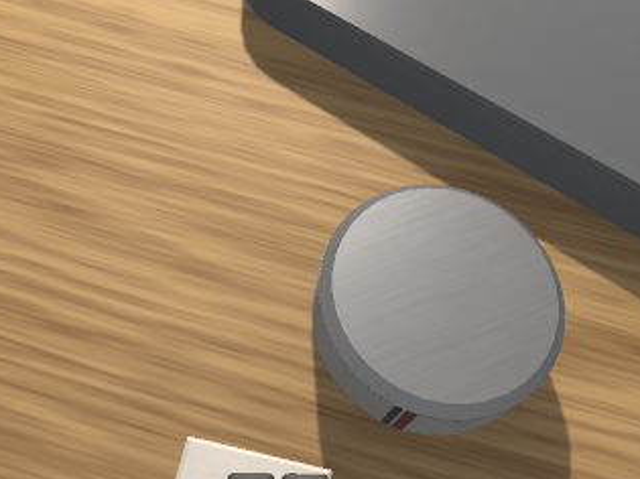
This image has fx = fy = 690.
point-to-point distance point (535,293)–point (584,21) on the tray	17.2 cm
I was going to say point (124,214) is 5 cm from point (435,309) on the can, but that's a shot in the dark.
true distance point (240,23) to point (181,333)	15.3 cm
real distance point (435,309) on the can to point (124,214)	12.8 cm
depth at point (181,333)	25.6 cm
